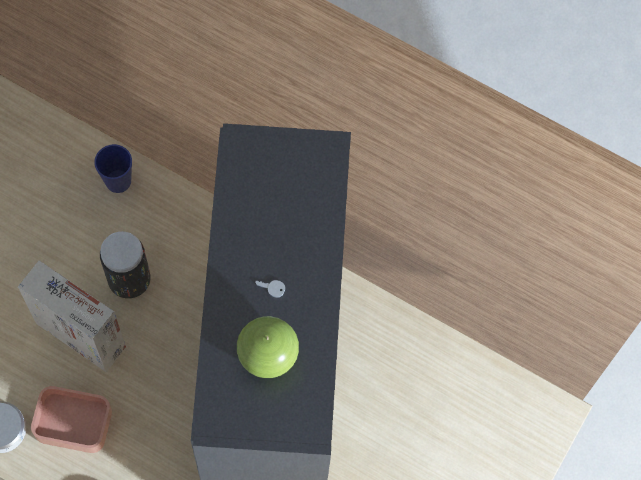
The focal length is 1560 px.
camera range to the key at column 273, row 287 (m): 2.12
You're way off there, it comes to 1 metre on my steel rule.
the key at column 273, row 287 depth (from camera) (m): 1
